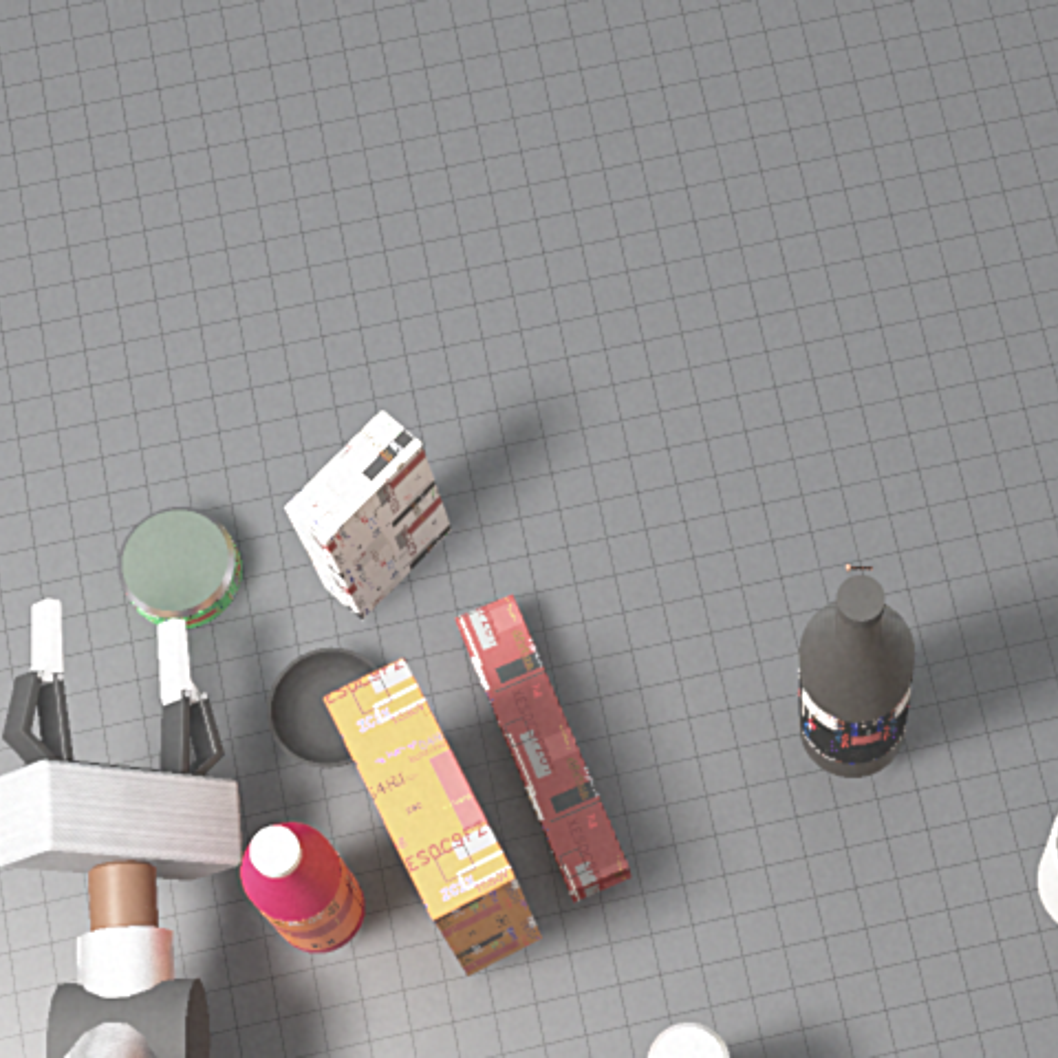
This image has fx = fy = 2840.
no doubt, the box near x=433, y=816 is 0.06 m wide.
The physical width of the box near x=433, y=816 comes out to 0.06 m.
